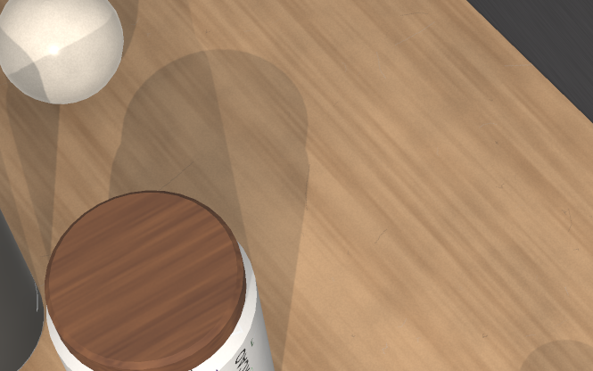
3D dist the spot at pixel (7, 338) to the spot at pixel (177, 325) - 119 millimeters
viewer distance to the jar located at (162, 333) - 562 millimeters
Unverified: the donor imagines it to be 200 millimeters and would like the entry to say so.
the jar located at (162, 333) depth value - 562 millimeters
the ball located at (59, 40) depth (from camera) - 703 millimeters
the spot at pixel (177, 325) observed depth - 564 millimeters
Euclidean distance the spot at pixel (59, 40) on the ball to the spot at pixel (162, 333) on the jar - 189 millimeters
